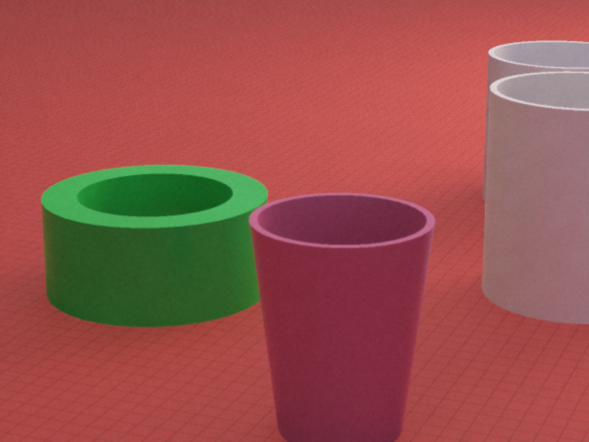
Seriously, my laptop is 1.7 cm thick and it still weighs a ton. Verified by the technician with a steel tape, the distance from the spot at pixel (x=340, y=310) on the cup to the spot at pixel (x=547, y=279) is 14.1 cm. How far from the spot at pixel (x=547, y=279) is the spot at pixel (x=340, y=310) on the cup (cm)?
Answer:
14.1 cm
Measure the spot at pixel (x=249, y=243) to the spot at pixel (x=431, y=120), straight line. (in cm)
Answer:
32 cm
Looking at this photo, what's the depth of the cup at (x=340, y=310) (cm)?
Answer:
39.5 cm
